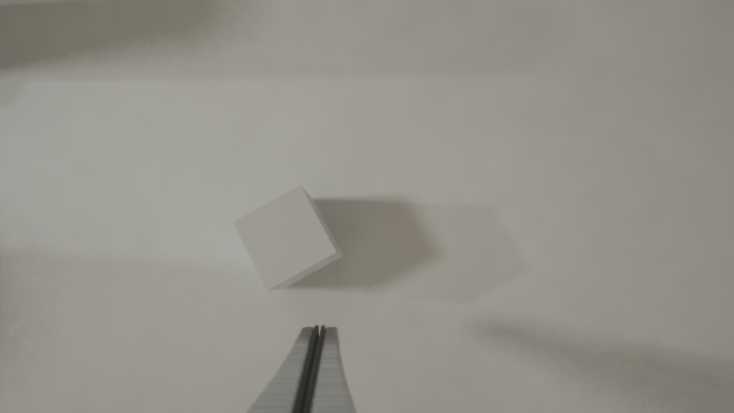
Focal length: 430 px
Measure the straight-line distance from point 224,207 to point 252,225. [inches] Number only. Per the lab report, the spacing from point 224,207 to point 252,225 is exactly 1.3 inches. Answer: 1.3
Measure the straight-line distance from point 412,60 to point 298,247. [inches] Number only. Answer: 3.5
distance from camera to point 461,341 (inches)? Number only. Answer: 6.1
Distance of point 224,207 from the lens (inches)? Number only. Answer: 6.5
